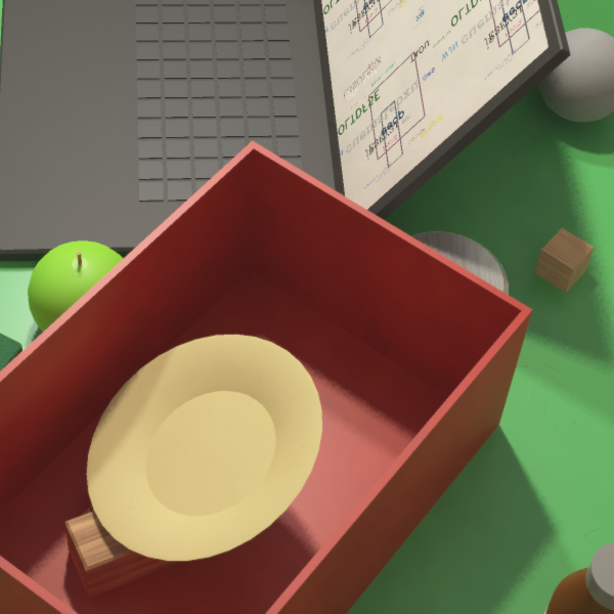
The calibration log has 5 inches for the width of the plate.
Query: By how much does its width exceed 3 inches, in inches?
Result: 2
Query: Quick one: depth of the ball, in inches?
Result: 39.1
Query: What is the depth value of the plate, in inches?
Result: 31.6
